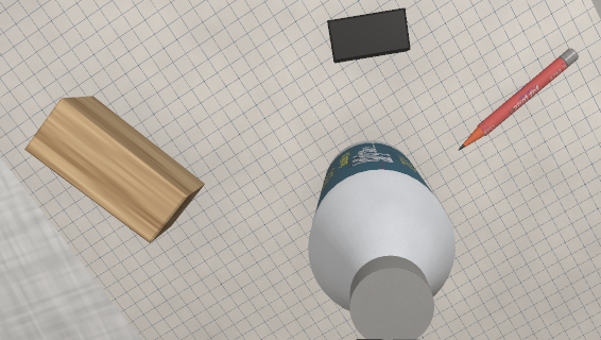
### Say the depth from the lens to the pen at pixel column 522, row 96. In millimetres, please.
358 mm.

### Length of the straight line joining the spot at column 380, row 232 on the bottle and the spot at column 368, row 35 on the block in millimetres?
177 mm.

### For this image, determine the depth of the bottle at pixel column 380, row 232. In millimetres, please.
209 mm.

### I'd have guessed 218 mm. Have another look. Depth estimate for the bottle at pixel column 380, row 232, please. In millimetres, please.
209 mm.

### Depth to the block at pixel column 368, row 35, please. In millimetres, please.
345 mm.

